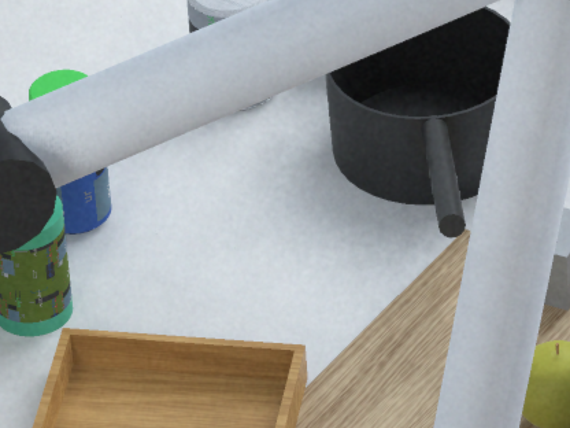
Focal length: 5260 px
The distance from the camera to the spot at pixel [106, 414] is 4.26 m.
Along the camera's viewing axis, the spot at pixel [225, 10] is 4.49 m out.
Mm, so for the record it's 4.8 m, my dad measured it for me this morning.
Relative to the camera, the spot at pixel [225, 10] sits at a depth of 4.8 m.
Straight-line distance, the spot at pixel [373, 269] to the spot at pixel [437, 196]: 0.15 m.
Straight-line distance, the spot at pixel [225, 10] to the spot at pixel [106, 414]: 0.45 m.
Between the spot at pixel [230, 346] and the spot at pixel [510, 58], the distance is 0.72 m.
